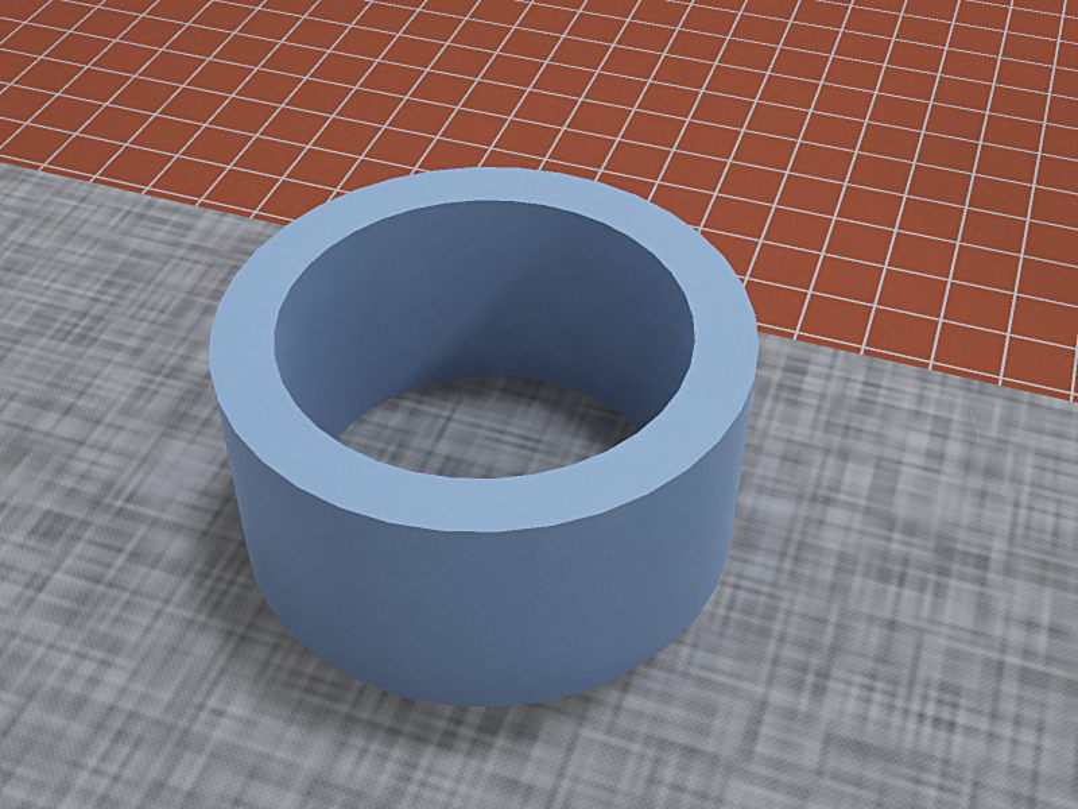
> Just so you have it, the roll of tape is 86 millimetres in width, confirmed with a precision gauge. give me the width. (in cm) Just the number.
8.6
